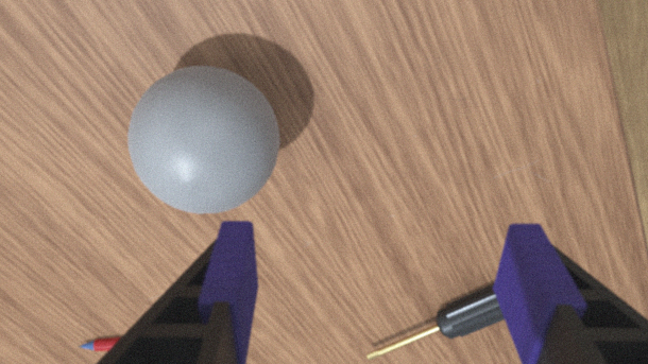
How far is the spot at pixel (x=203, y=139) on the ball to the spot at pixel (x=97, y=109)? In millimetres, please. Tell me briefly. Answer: About 99 mm.
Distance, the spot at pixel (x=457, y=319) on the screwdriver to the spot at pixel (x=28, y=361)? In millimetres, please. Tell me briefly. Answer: Roughly 344 mm.
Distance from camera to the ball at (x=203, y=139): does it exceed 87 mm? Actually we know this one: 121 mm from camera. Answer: yep
